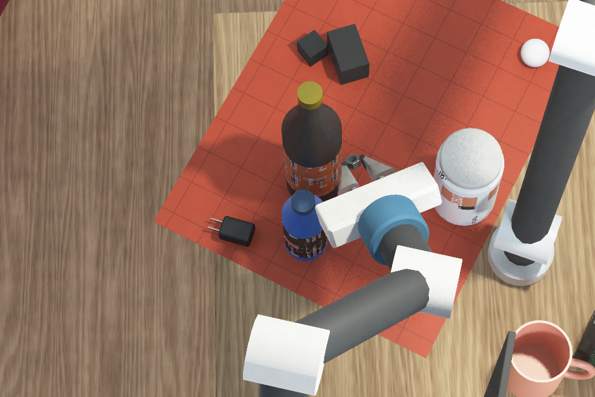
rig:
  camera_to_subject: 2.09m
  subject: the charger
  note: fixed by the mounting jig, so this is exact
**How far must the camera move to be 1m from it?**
1.09m

